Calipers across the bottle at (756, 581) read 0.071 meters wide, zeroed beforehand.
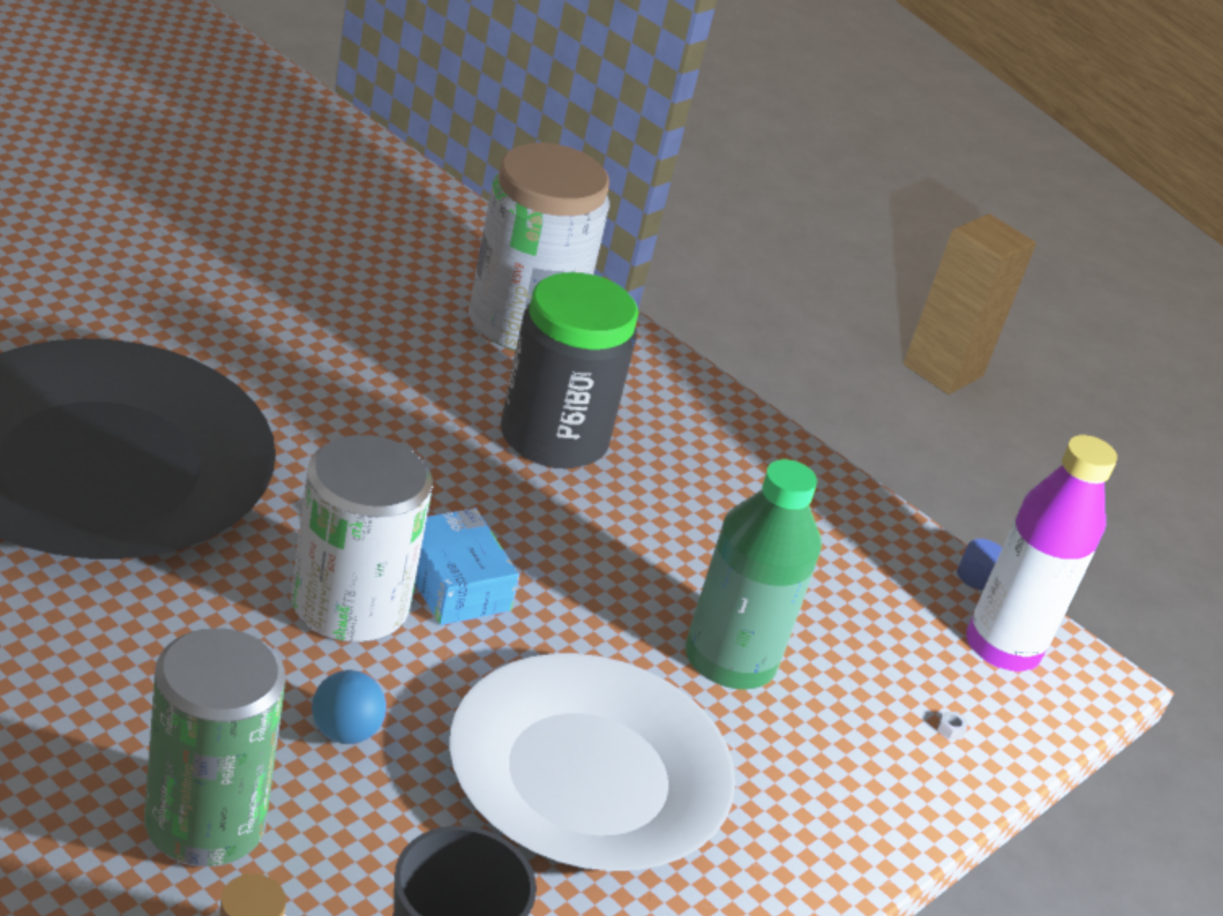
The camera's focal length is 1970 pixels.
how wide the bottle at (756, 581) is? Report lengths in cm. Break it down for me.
Physical size = 7.1 cm, as given
So the width is 7.1 cm.
